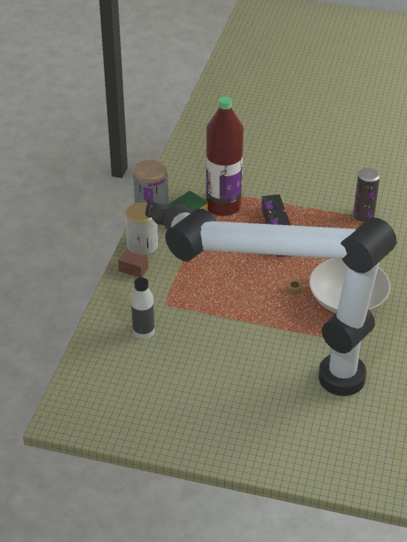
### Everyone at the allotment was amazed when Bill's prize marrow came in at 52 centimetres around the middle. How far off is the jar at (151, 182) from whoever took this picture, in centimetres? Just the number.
263

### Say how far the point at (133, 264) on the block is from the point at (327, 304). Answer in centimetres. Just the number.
46

